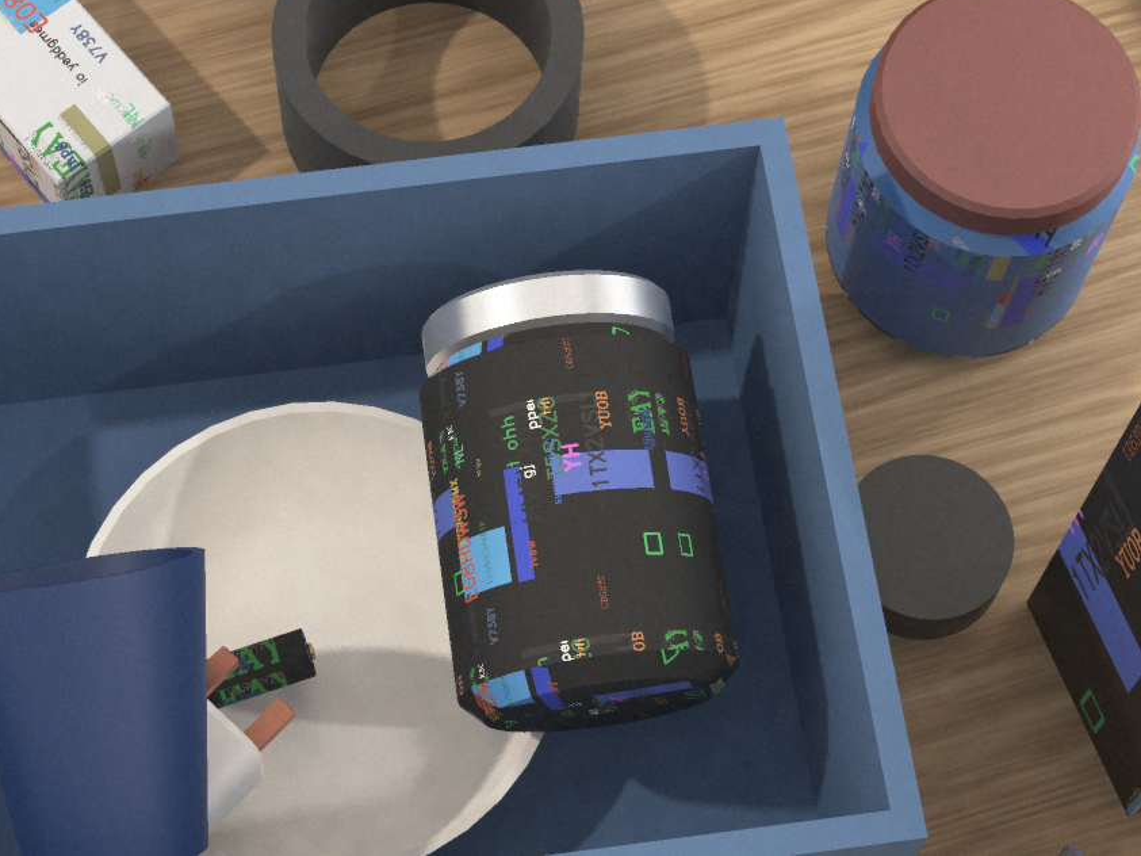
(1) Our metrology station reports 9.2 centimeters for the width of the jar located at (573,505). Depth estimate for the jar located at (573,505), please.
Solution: Around 91.1 centimeters
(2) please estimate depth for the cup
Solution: Around 86.6 centimeters
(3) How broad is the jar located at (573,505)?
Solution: 9.2 centimeters
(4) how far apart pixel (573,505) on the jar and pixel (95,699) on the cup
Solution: Around 16.5 centimeters
